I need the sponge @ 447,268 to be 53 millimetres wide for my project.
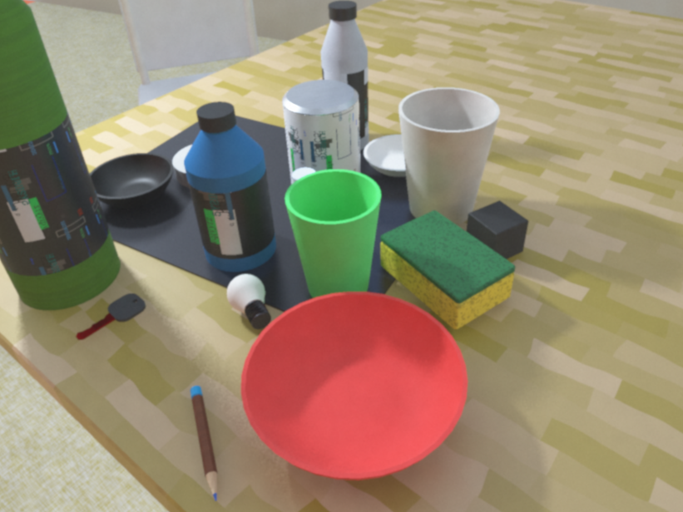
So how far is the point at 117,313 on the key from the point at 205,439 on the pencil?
155 millimetres
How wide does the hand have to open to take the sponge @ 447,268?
69 millimetres
